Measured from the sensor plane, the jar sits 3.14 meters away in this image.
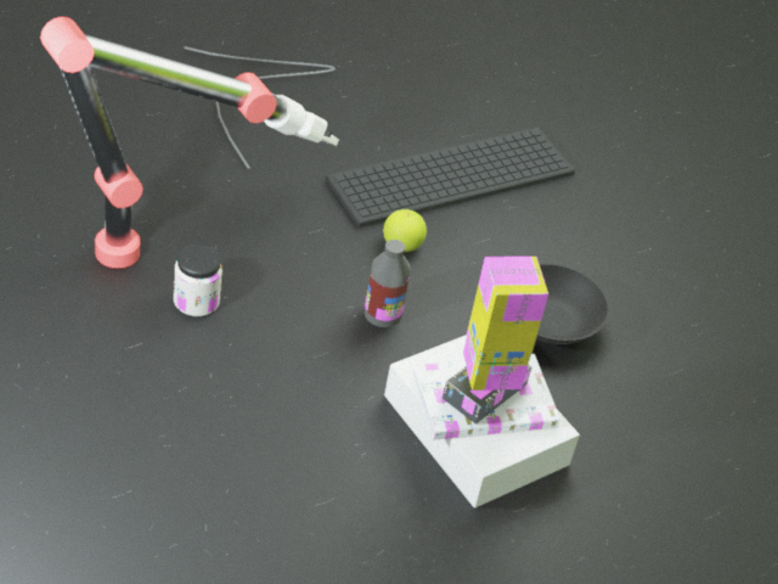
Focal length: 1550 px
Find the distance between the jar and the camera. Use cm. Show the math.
Depth = 314.0 cm (as stated)
So the depth is 314.0 cm.
